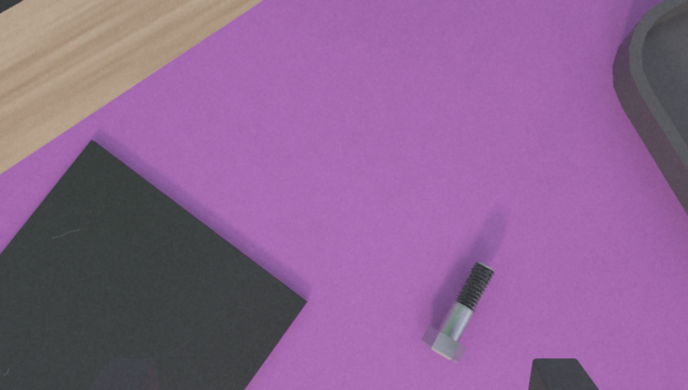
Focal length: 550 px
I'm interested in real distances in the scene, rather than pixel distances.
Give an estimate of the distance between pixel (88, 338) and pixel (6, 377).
0.033 m
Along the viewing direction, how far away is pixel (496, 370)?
0.184 m
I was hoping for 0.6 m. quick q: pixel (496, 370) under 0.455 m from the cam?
Yes
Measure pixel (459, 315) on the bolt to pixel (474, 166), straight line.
0.054 m
